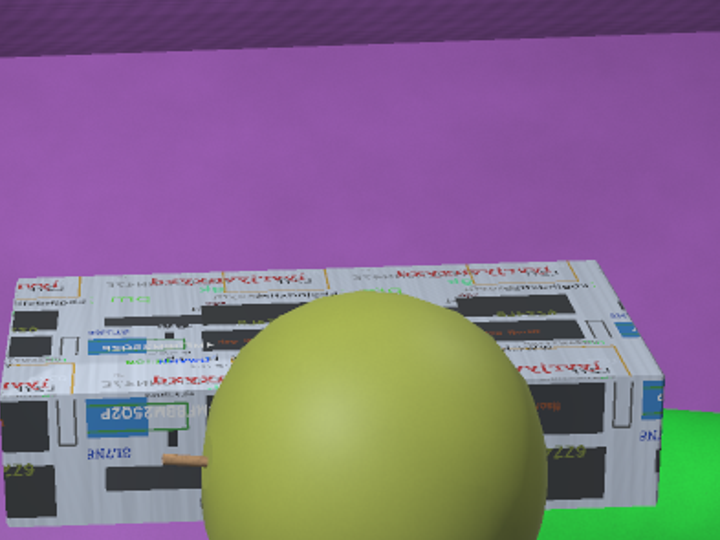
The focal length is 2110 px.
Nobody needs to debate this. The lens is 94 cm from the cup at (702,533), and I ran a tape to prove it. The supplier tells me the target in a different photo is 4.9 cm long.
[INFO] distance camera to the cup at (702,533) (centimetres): 94
